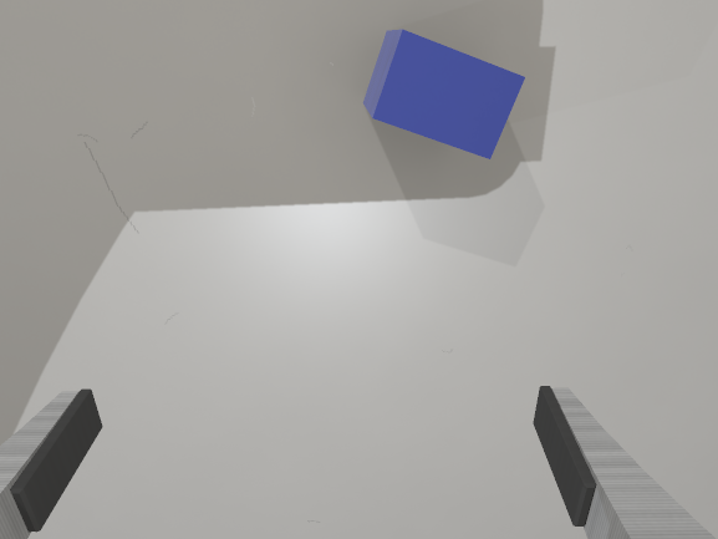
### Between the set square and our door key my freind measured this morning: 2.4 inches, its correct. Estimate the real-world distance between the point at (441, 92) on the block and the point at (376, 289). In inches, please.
Straight-line distance, the point at (441, 92) on the block to the point at (376, 289): 3.5 inches.

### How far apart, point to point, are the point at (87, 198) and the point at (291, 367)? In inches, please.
Going straight from the point at (87, 198) to the point at (291, 367) covers 4 inches.

